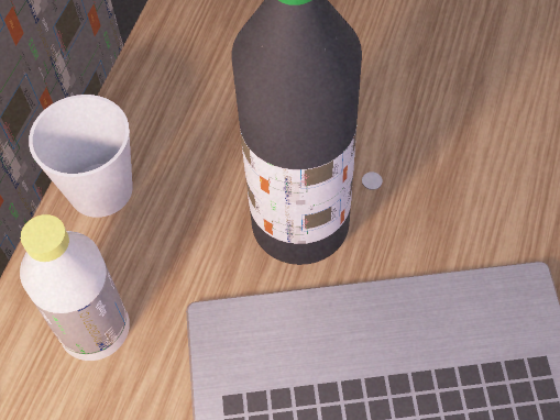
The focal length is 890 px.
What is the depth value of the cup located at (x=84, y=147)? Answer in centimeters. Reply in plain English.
I'd estimate 81.1 cm.
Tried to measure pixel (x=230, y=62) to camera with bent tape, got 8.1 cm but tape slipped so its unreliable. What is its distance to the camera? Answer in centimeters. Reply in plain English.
I'd estimate 89.3 cm.
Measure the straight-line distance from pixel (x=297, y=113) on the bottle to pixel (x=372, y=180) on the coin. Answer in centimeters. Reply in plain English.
It comes to 24.6 cm.
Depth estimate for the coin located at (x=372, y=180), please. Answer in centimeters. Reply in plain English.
The coin located at (x=372, y=180) sits about 81.6 cm away.
